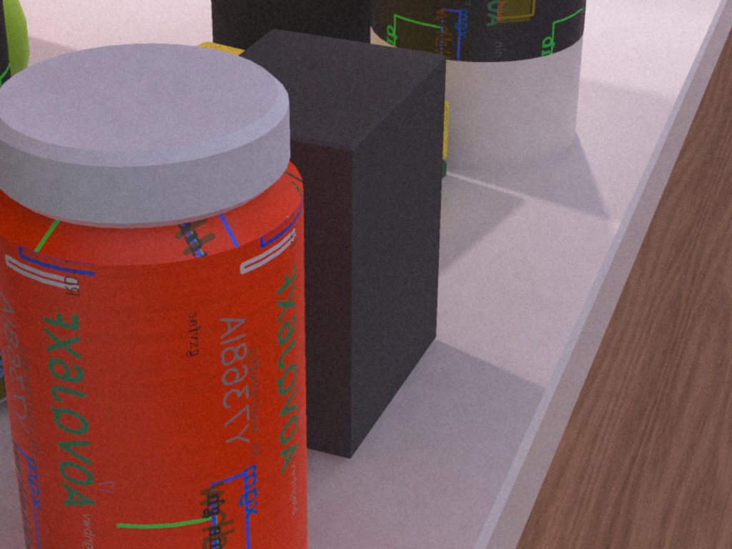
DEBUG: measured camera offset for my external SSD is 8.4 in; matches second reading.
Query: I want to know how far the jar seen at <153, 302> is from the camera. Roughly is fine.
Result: 11 in.
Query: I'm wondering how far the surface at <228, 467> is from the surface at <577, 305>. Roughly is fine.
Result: ~7 in
